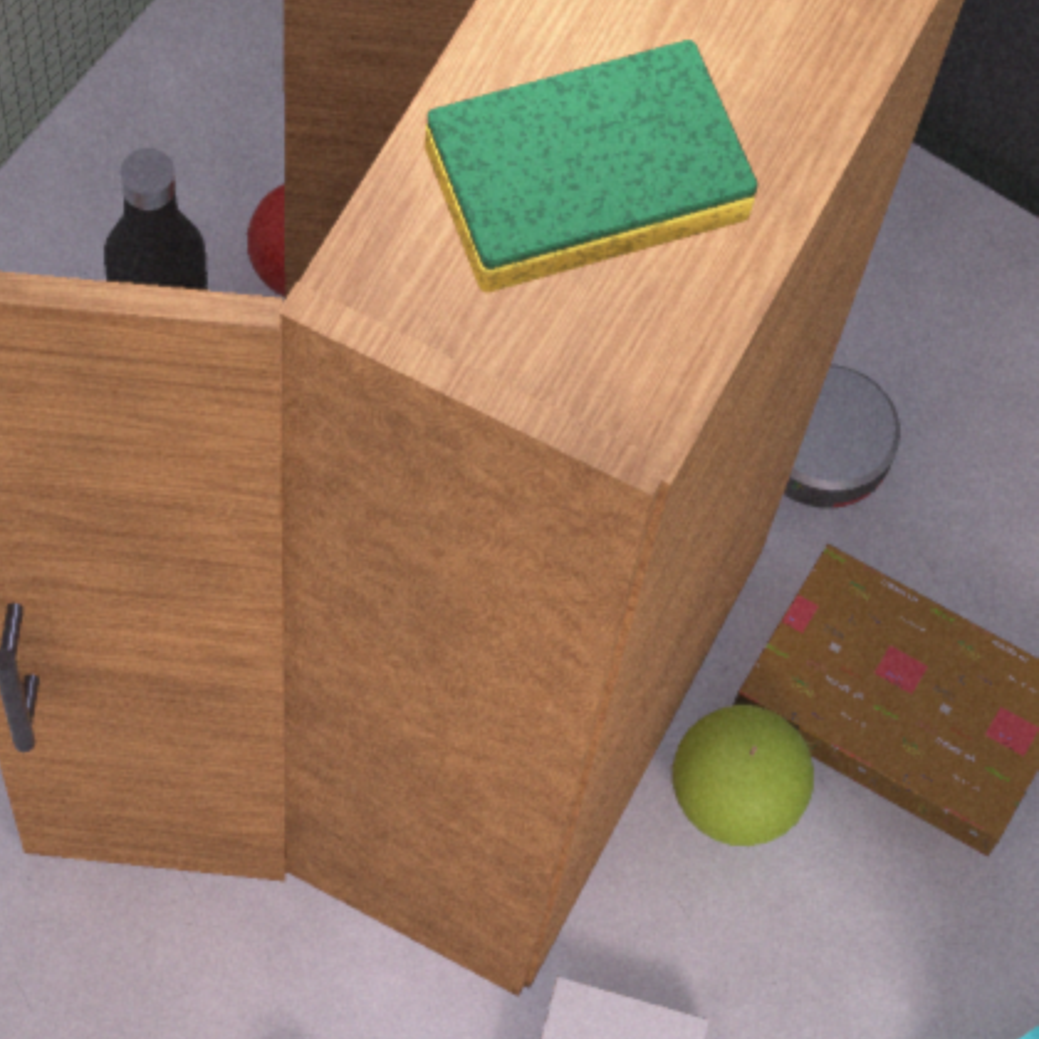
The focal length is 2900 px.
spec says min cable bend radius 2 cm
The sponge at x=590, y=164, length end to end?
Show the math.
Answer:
Depth ≈ 106.1 cm
Endpoints: (446, 204), (730, 125)
Apparent size = √((730 − 446)² + (204 − 125)²) = 295 px
Real size = depth × apparent size ÷ focal length = 106.1 × 295 ÷ 2900 = 10.8 cm
